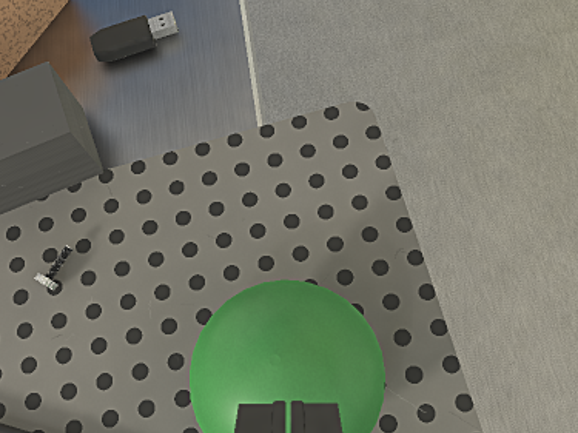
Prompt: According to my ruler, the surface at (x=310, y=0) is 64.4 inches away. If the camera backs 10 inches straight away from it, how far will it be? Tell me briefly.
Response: That would be 74.4 inches.

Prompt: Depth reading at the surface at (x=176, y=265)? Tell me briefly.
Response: The distance between the lens and the surface at (x=176, y=265) is 15.4 inches.

